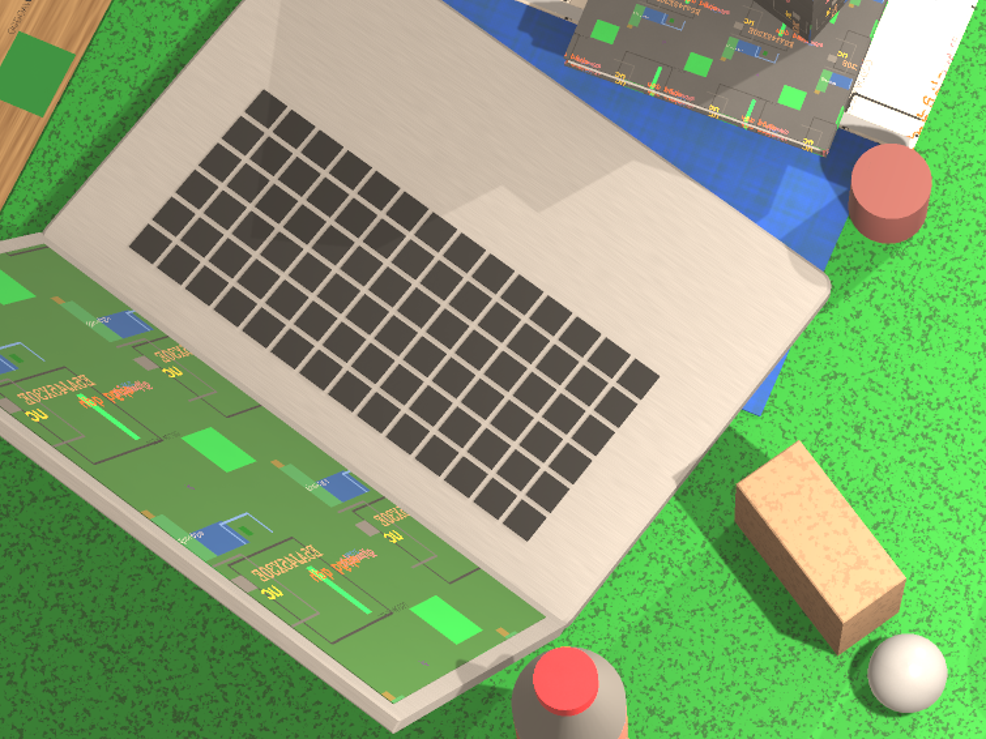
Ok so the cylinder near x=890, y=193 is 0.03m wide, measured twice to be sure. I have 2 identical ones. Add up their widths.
0.06m
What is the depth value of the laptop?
Approx. 1.46m
